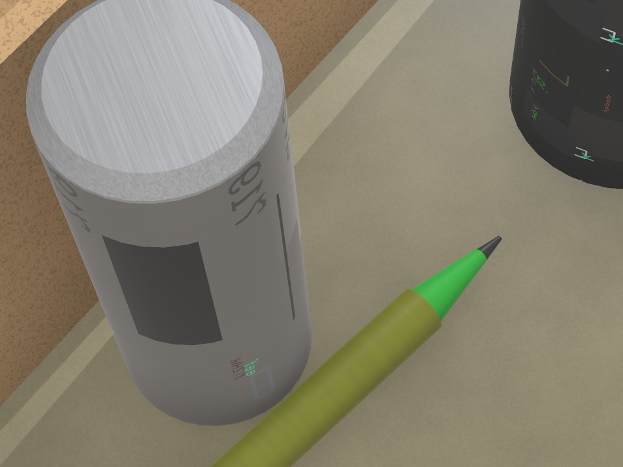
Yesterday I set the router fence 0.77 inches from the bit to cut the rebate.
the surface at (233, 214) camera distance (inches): 12
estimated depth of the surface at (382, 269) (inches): 16
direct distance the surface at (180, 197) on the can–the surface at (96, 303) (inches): 6
